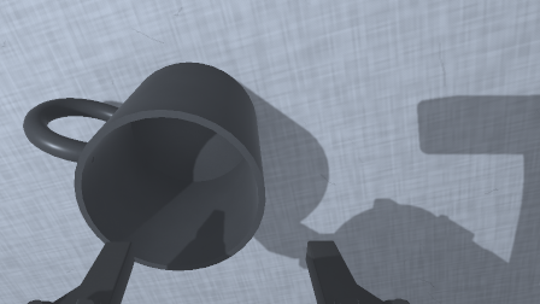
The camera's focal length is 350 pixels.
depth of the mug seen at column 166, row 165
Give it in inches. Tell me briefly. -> Depth: 8.8 inches.
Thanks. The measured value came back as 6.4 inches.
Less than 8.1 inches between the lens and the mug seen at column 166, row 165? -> yes
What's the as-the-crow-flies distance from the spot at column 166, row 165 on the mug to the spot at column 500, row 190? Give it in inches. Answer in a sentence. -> I get 6.4 inches.
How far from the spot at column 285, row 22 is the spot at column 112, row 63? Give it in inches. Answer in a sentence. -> It comes to 2.9 inches.
